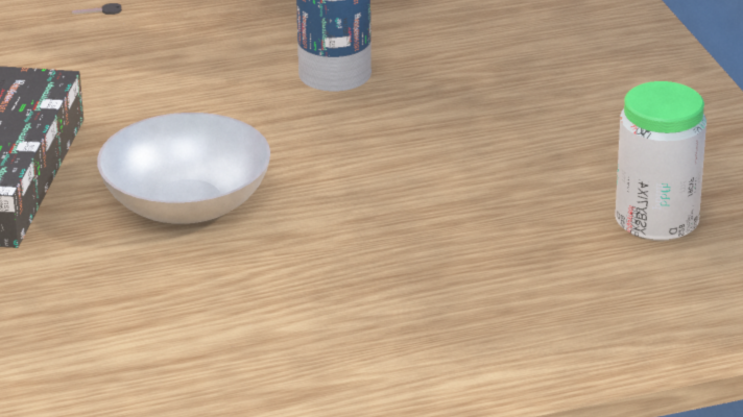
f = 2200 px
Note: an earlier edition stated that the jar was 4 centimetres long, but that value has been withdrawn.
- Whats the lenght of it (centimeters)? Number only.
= 15
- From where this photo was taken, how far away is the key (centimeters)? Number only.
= 242
